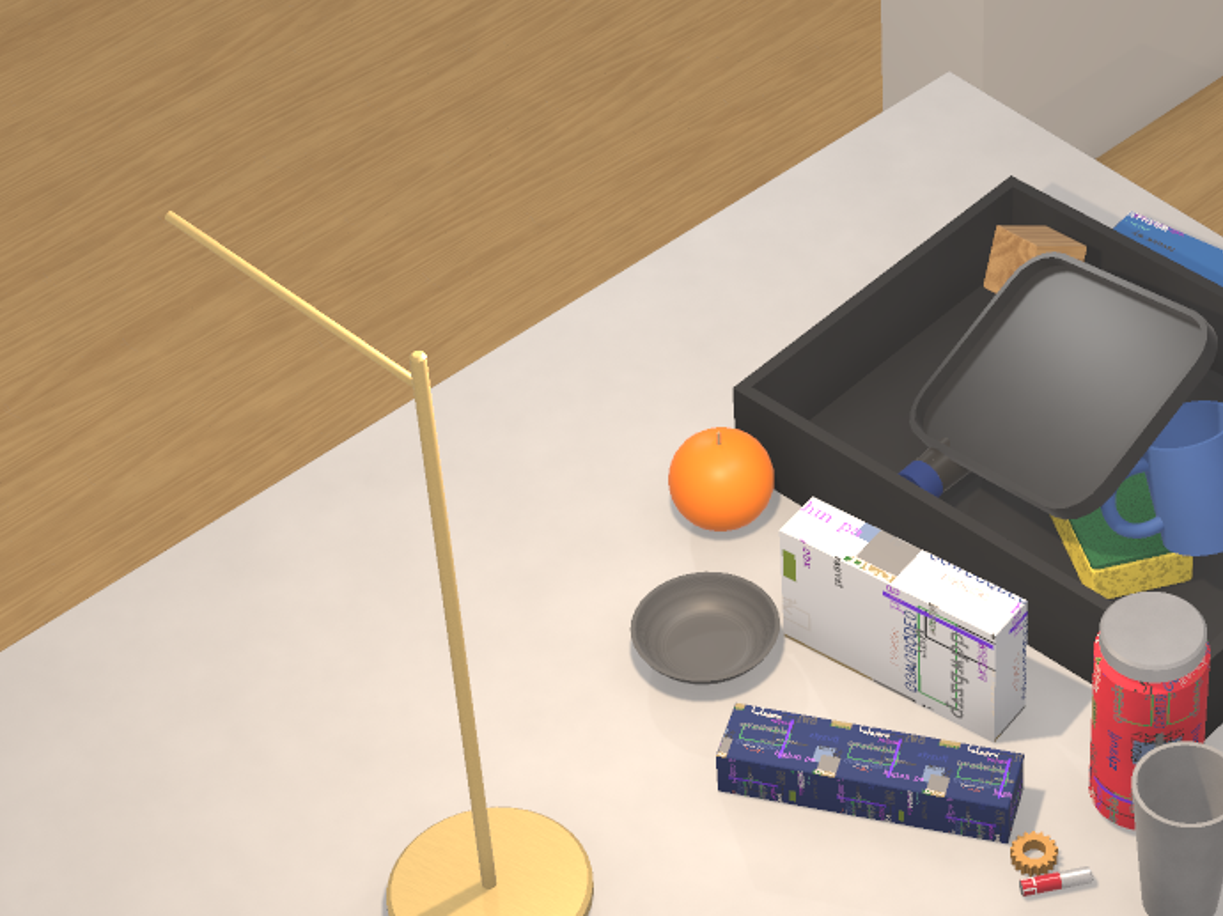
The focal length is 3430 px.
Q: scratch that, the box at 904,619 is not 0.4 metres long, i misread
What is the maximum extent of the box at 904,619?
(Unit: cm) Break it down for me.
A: Distance from the camera ~ 219.7 cm
Opposite edges: (780, 557), (1026, 679)
Size in pixels = sqrt((1026 - 780)**2 + (679 - 557)**2) = 275 px
Real size = distance from the camera * size in pixels / focal length = 219.7 * 275 / 3430 = 17.6 cm
